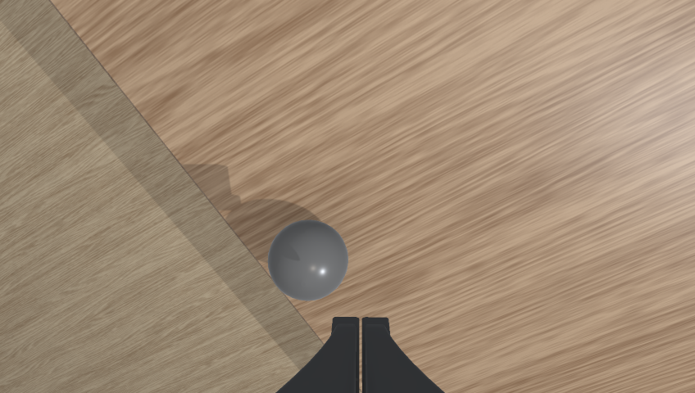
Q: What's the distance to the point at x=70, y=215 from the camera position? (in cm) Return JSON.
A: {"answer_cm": 122.3}
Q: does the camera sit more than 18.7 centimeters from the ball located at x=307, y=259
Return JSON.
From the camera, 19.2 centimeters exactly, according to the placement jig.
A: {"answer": true}
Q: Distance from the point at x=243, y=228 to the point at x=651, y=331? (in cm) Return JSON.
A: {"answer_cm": 26.2}
